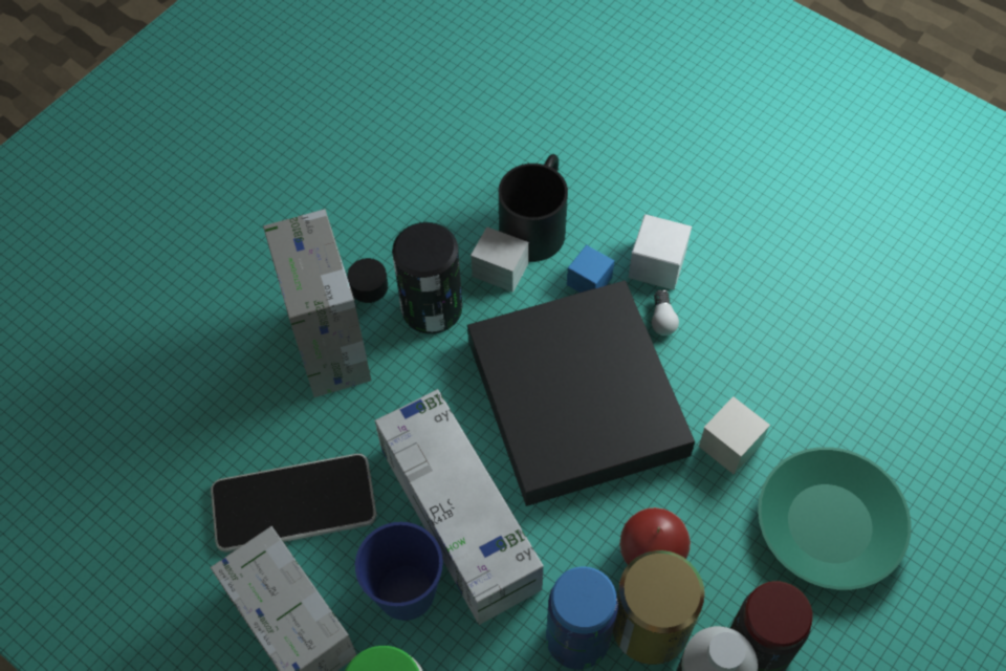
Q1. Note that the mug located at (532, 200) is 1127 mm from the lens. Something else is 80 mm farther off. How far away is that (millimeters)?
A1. That would be 1207 mm.

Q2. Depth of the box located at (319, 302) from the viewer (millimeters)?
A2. The camera is 936 mm from the box located at (319, 302).

